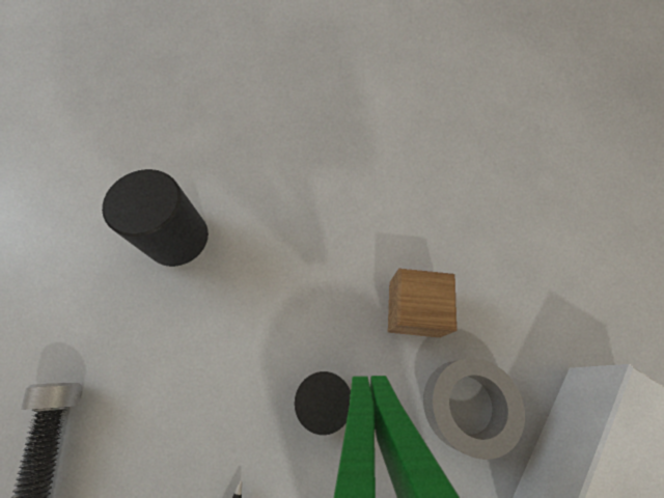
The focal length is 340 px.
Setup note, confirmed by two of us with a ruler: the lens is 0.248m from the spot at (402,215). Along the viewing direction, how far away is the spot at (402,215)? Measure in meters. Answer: 0.248m
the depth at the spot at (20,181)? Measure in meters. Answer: 0.25m
